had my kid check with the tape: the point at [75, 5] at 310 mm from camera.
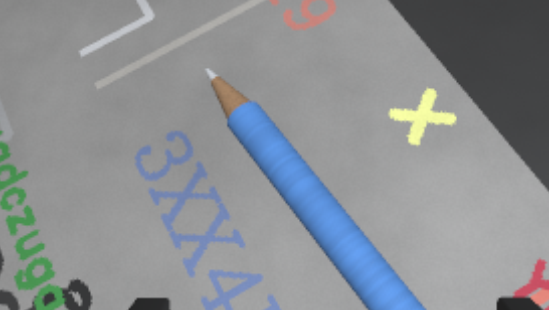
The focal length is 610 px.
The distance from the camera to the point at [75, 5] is 310 mm.
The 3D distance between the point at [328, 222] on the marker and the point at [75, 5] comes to 180 mm.
